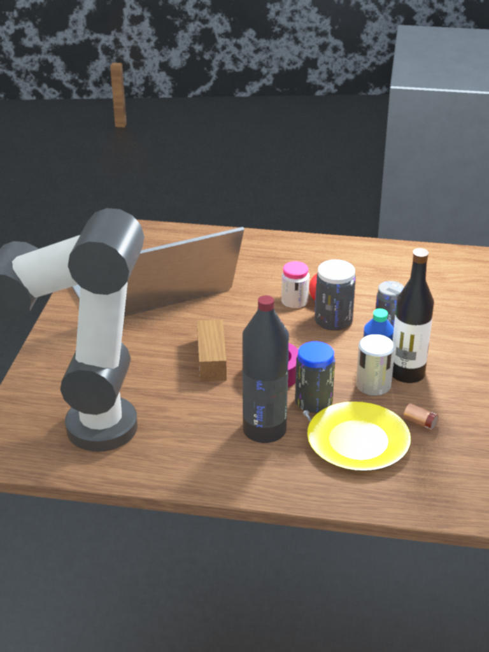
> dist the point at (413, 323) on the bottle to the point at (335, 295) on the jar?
24 cm
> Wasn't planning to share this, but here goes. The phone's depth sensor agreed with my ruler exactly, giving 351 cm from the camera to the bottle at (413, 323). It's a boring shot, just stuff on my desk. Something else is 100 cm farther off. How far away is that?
451 cm
